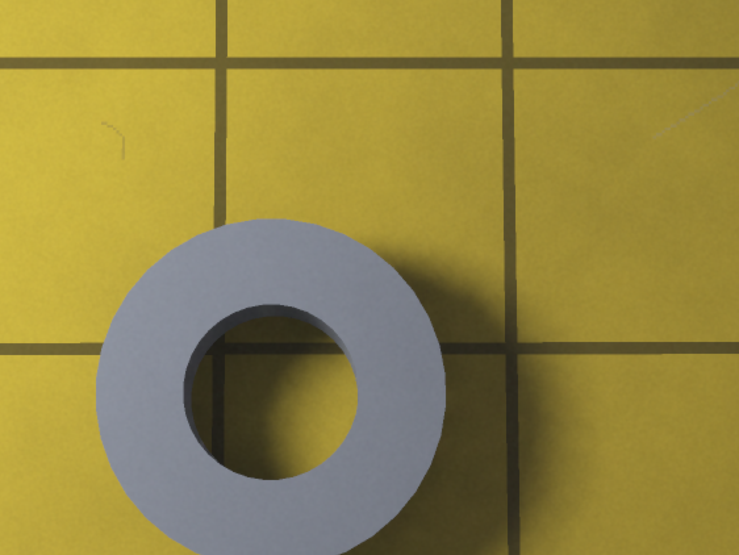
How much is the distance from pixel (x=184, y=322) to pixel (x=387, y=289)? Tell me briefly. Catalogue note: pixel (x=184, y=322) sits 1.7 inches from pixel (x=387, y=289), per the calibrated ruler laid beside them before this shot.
You said it's 1.7 inches.

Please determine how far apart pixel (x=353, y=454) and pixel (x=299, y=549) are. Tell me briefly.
0.9 inches

